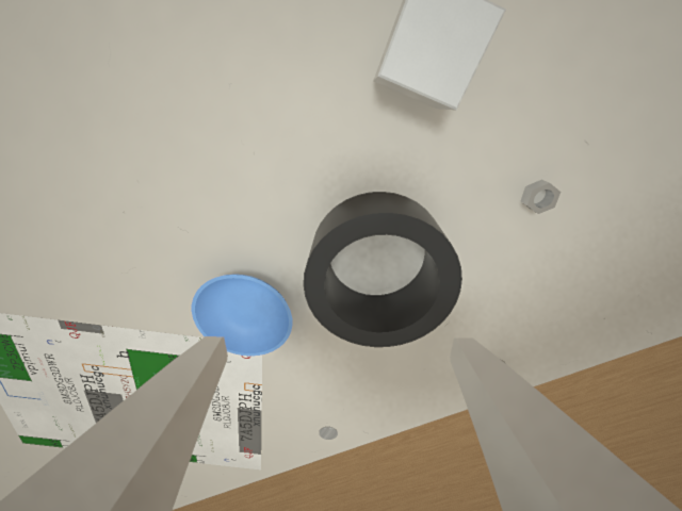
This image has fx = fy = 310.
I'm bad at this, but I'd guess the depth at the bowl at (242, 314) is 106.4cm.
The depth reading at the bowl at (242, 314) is 27.3cm.
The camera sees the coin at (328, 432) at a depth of 34.6cm.
